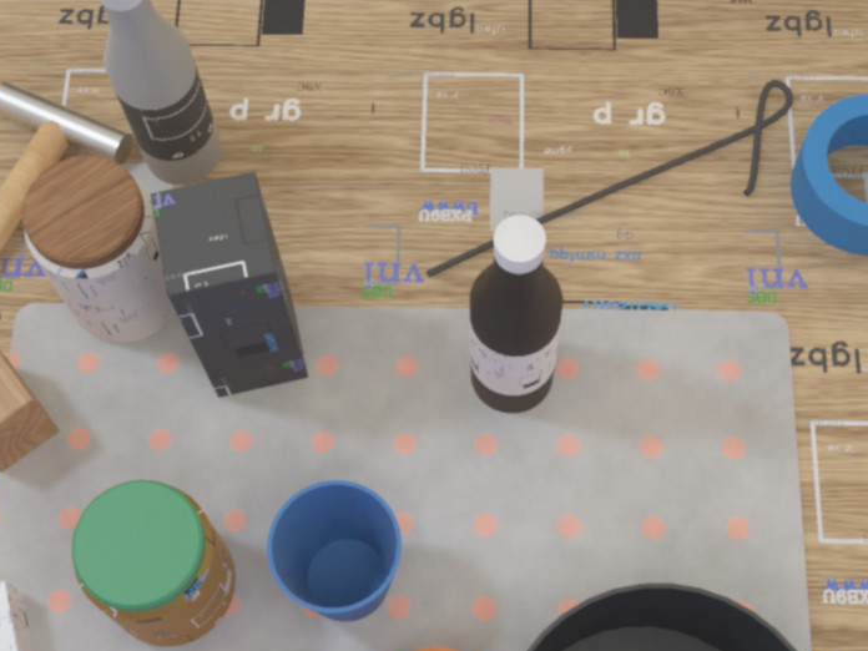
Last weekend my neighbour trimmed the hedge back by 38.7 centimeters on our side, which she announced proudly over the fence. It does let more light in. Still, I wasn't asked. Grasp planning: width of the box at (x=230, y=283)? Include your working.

Depth ~ 91.4 cm
Edges: (169, 298), (285, 273)
Apparent size = sqrt((285 - 169)**2 + (298 - 273)**2) = 119 px
Focal length ~ 1490 px
True size = depth * apparent size / focal length = 91.4 * 119 / 1490 = 7.3 cm
